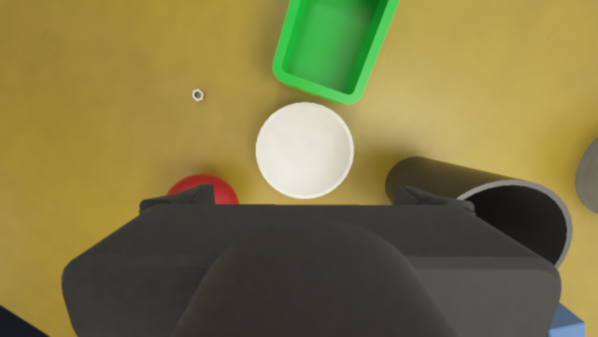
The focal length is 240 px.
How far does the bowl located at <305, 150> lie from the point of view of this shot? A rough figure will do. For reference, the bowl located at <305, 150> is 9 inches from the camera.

9 inches

